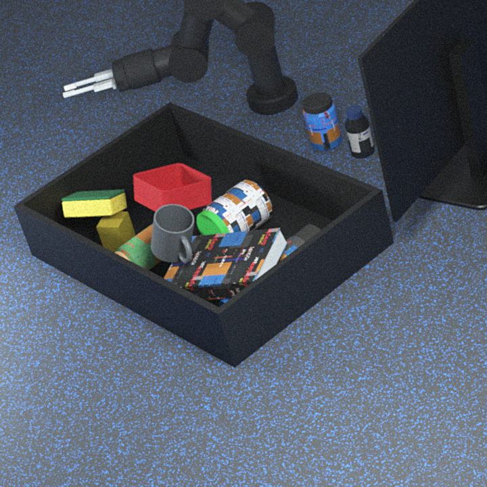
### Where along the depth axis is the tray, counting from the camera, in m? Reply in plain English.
The distance between the lens and the tray is 3.19 m.

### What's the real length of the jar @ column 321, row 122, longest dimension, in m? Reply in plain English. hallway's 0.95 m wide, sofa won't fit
The span of the jar @ column 321, row 122 along its longest direction is 0.12 m.

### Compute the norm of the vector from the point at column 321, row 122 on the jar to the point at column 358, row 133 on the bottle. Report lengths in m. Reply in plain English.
A straight line from the point at column 321, row 122 on the jar to the point at column 358, row 133 on the bottle would be 0.08 m long.

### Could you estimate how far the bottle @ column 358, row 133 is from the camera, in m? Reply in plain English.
The distance from the camera to the bottle @ column 358, row 133 is 3.26 m.

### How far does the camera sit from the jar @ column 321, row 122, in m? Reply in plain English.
The range from the camera to the jar @ column 321, row 122 is 3.29 m.

